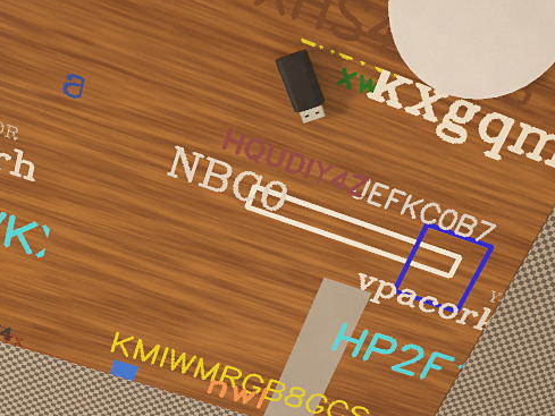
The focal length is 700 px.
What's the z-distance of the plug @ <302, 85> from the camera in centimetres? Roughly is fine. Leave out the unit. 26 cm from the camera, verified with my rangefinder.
26
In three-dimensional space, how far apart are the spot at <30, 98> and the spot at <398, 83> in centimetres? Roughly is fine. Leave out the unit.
14
